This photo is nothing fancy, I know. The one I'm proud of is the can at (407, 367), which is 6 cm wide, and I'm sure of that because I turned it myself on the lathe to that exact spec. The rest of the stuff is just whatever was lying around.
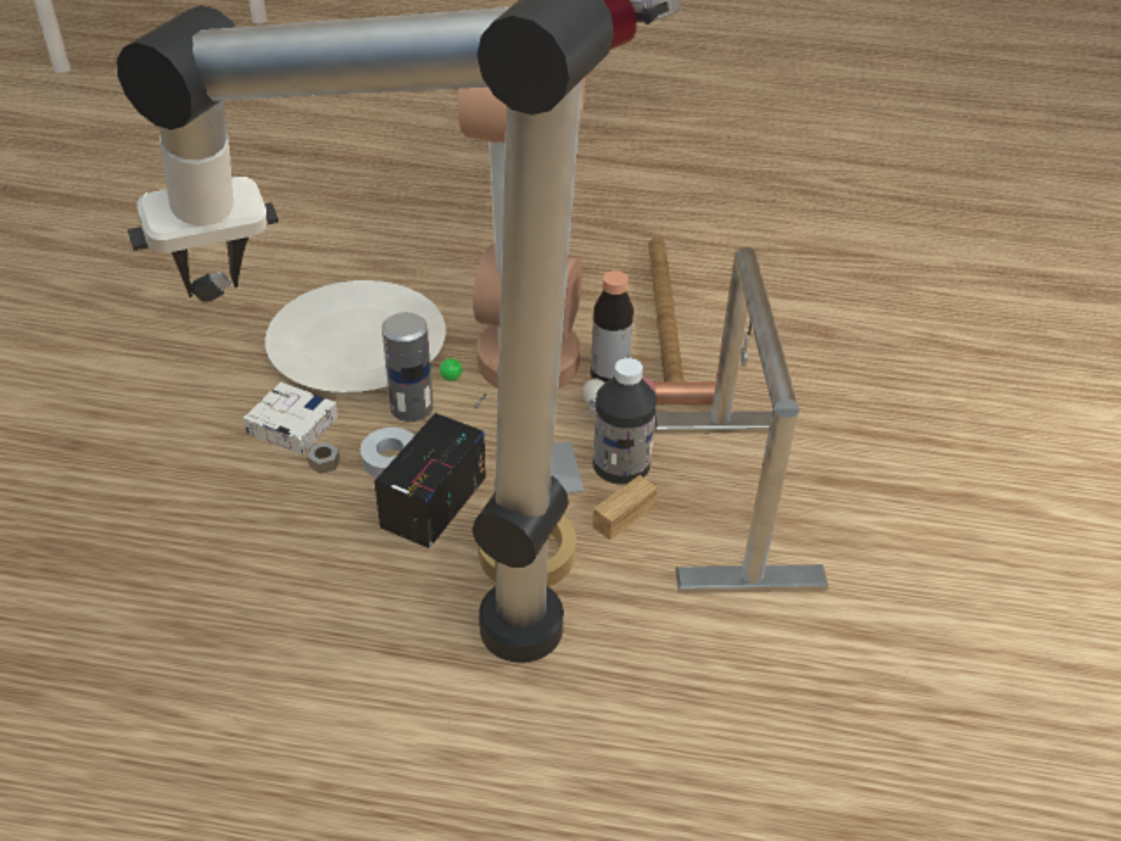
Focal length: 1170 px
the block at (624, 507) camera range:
151 cm.
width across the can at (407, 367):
6 cm.
